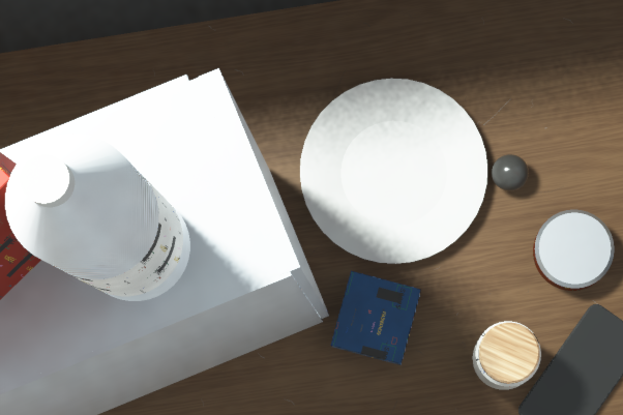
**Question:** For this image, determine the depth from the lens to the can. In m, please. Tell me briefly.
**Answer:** 1.66m.

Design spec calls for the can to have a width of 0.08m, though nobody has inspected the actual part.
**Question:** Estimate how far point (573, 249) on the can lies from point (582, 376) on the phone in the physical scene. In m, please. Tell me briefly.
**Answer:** About 0.14m apart.

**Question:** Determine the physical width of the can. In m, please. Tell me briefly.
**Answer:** Just about 0.09m.

